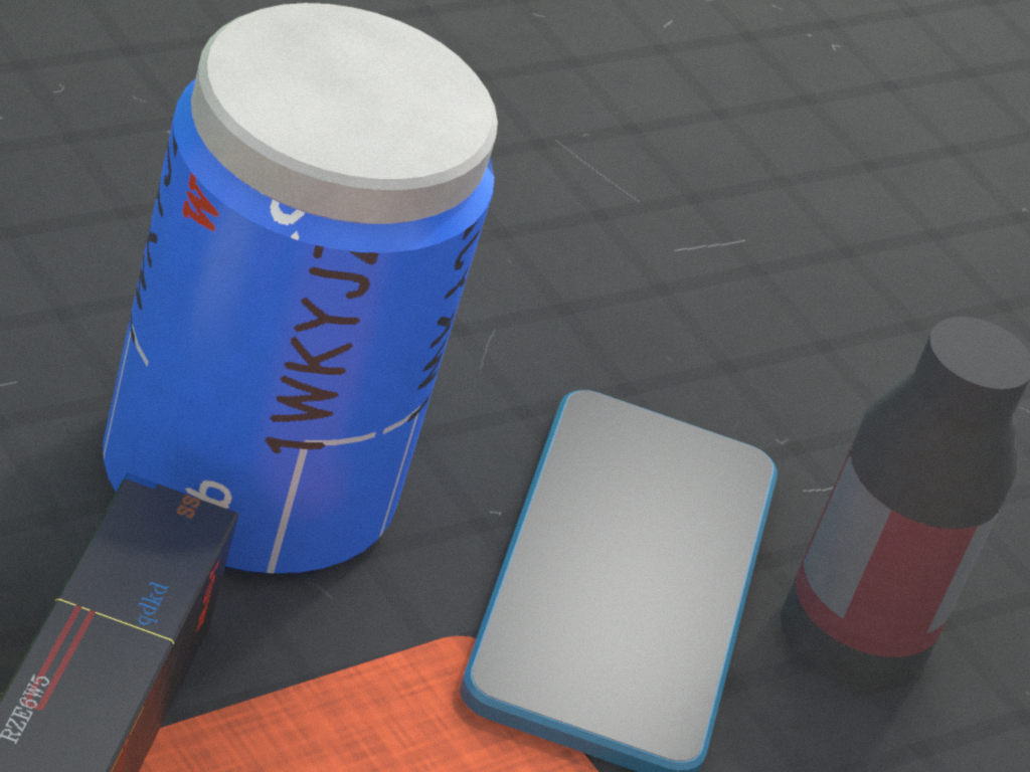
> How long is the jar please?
about 16.1 cm
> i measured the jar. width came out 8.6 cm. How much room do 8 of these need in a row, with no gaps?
68.8 cm
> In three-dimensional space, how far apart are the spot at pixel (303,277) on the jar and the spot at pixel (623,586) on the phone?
about 15.7 cm
